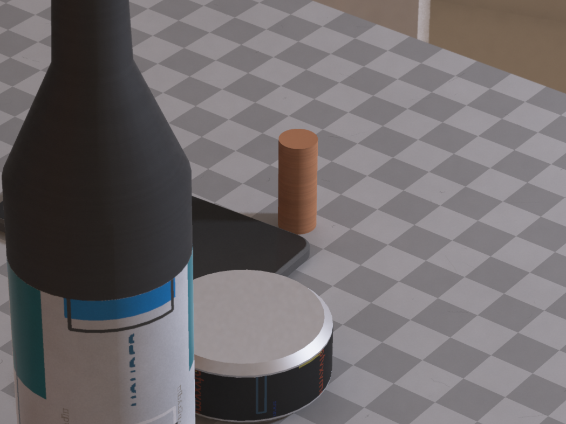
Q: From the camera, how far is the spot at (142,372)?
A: 101.1cm
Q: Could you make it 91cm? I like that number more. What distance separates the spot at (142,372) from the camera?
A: 101.1cm
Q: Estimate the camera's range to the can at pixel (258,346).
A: 115.6cm
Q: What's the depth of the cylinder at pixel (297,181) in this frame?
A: 128.2cm
